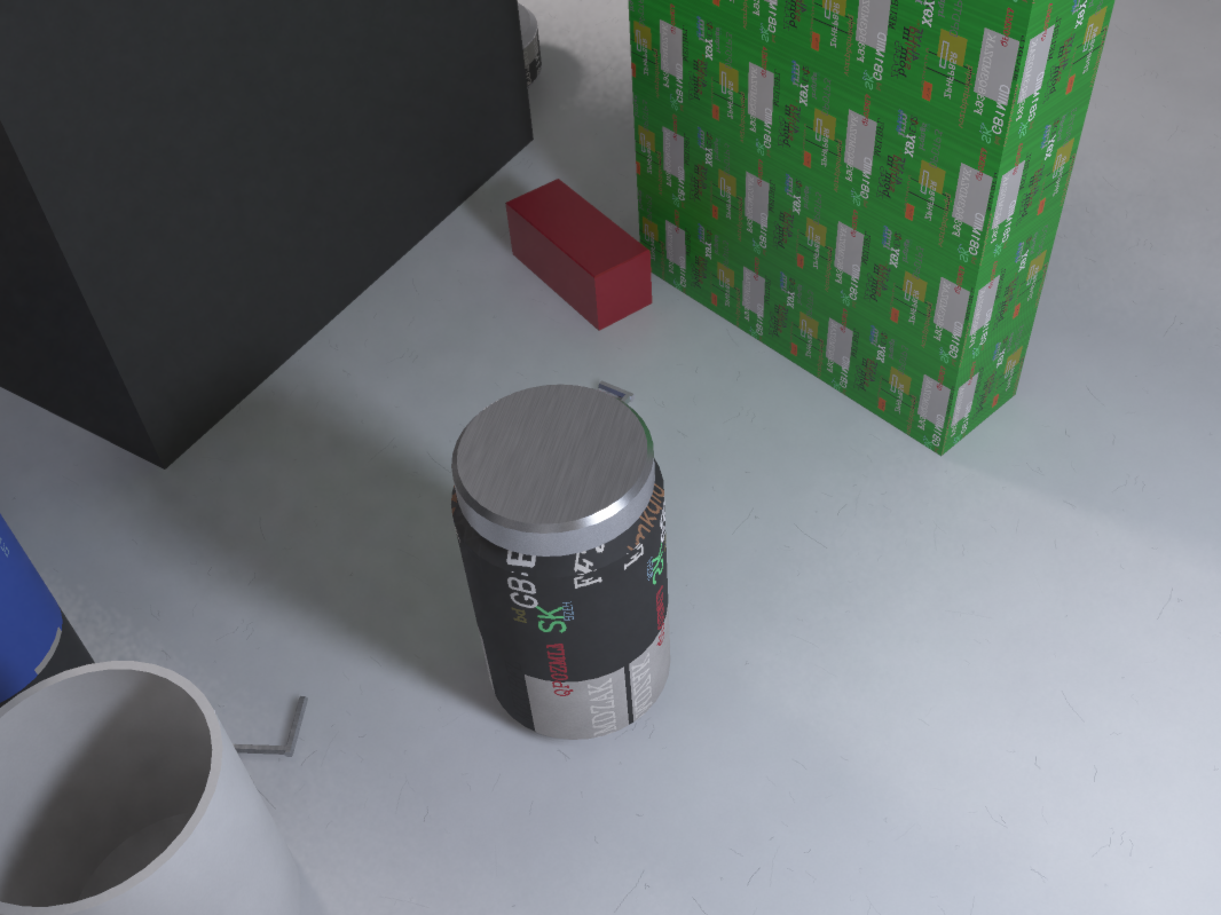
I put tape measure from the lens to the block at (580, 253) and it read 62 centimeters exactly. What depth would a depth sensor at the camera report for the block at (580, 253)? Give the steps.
Distance from the camera = 62.0 cm (your figure)
So the depth is 62.0 cm.
